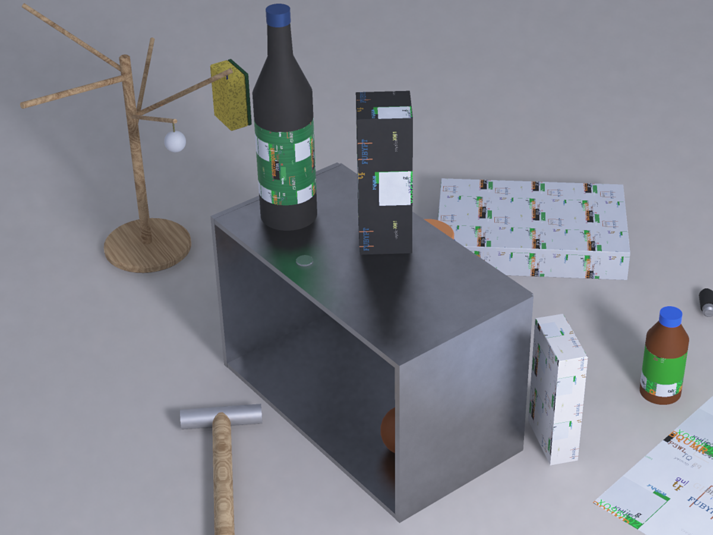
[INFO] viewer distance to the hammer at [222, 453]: 1.93 m
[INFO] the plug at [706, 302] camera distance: 2.18 m
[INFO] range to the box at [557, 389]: 1.86 m
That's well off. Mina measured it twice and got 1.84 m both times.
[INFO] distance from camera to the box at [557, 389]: 1.84 m
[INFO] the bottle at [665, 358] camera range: 1.96 m
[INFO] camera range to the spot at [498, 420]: 1.87 m
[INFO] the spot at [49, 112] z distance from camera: 2.68 m
